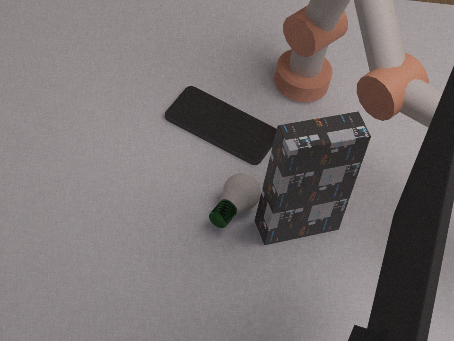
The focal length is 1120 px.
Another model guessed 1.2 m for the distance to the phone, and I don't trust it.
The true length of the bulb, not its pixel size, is 0.07 m.
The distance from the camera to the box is 1.3 m.
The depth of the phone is 1.48 m.
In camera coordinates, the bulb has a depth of 1.37 m.
